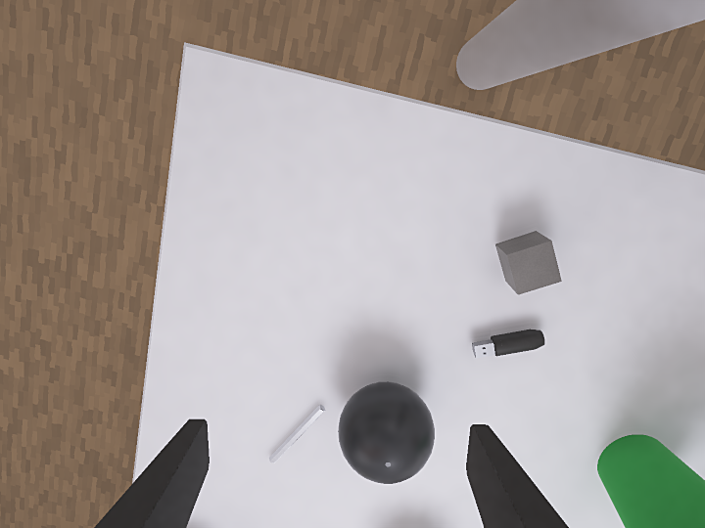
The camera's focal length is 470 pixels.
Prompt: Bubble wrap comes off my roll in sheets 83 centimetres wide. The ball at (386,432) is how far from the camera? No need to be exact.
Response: around 25 centimetres

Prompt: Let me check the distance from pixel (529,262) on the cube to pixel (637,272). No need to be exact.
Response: around 8 centimetres

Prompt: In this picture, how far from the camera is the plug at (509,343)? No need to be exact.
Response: around 27 centimetres

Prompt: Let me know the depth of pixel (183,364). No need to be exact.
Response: around 30 centimetres

